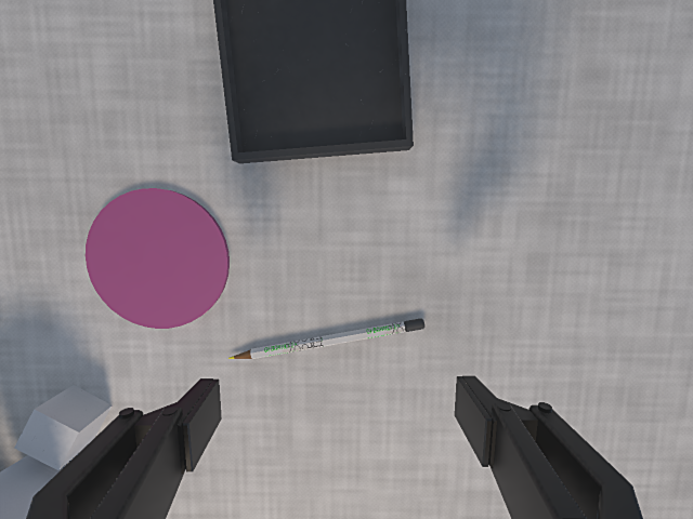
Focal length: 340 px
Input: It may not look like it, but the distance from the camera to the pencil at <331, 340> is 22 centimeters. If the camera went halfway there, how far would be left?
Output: 11 centimeters
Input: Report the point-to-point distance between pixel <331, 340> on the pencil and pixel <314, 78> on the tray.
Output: around 16.2 centimeters
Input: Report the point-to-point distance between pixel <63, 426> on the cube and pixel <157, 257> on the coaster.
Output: around 11.4 centimeters
